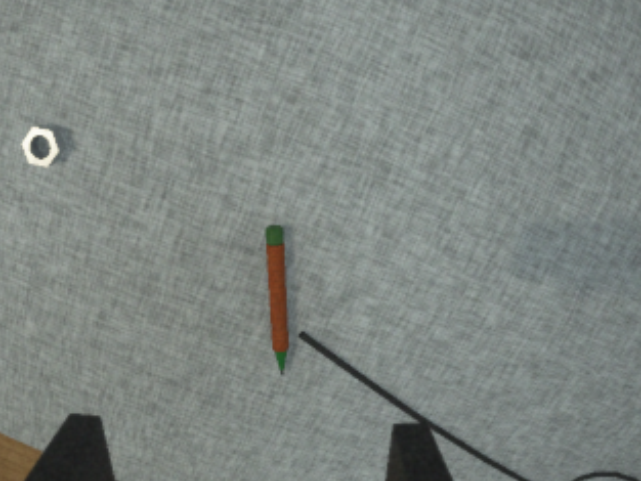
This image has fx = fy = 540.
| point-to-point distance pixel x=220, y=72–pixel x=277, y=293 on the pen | 0.116 m |
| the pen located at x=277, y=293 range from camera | 0.279 m |
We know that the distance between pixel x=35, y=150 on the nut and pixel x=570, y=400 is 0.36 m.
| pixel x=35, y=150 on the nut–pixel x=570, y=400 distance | 0.36 m |
